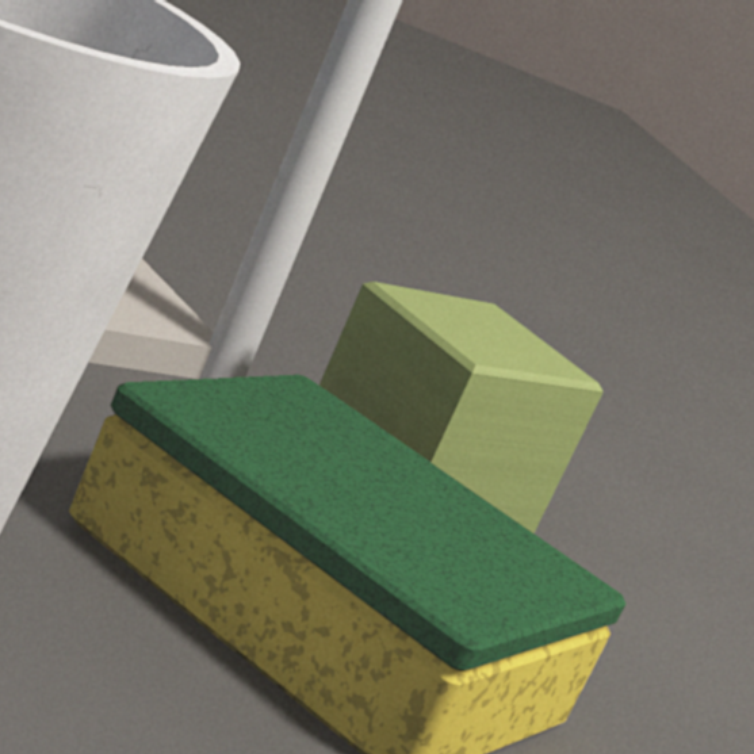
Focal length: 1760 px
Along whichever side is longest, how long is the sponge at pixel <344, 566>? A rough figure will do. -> around 10 cm
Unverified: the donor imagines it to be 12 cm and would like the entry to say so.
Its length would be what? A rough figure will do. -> around 10 cm
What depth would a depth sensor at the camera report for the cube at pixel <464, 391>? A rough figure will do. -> around 39 cm
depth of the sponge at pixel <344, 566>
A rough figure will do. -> around 30 cm
